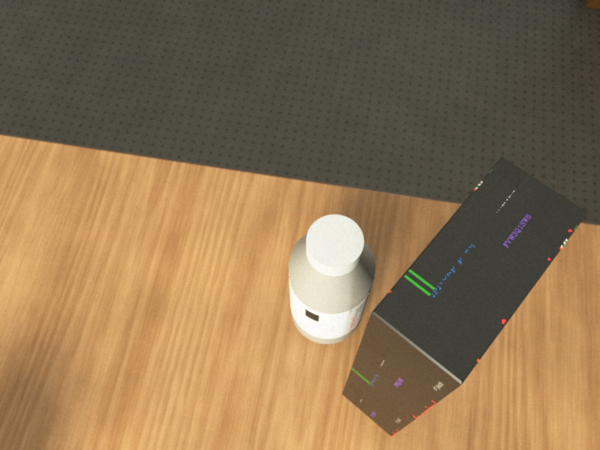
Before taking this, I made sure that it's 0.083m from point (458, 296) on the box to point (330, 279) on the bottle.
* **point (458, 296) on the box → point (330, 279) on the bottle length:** 0.083m
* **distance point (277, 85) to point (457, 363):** 1.121m
